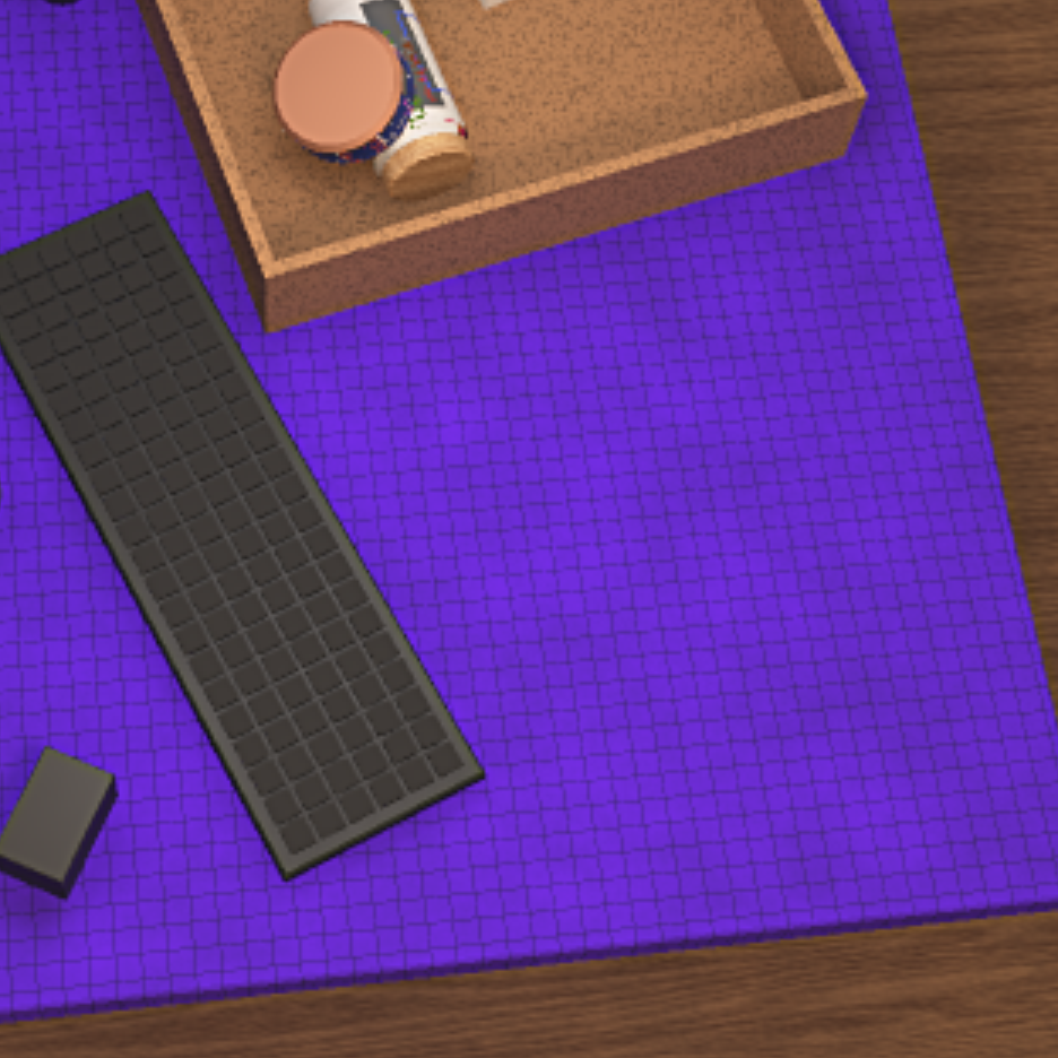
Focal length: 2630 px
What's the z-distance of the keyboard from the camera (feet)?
5.1 feet
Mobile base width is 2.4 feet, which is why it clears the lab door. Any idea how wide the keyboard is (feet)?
0.4 feet
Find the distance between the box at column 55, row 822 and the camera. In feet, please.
4.8 feet
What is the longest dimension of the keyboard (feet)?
1.4 feet
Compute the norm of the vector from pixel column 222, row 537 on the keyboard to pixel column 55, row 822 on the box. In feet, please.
0.7 feet
